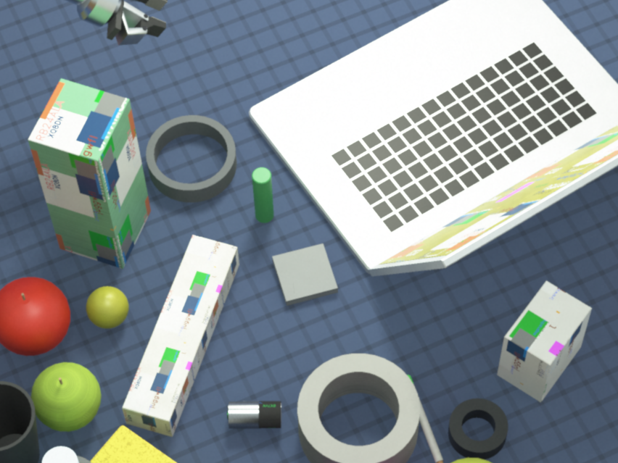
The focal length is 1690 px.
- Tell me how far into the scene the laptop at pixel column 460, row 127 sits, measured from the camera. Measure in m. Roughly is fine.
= 1.8
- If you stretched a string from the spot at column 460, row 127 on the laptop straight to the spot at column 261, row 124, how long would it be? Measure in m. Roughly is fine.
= 0.2
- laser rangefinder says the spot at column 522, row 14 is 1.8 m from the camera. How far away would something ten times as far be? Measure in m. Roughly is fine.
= 18
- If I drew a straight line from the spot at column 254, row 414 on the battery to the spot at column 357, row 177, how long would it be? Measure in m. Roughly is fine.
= 0.3
